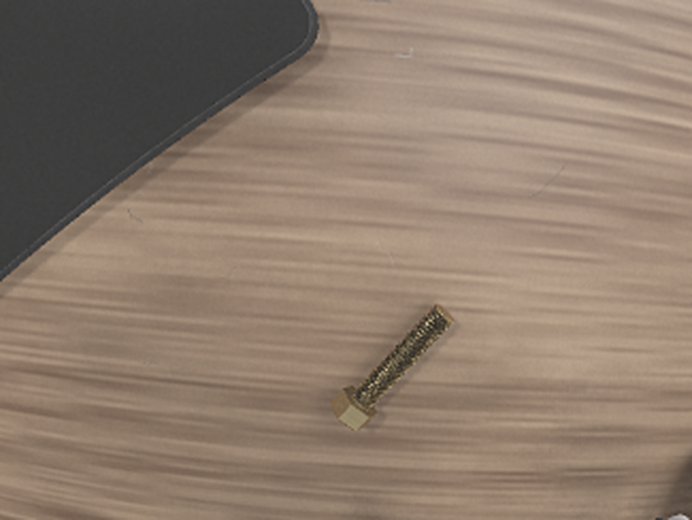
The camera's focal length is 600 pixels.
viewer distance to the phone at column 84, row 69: 16 cm.
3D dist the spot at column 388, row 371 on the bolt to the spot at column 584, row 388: 7 cm.
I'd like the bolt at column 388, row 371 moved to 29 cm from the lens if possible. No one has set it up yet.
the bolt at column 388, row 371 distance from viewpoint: 18 cm.
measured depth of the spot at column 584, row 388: 19 cm.
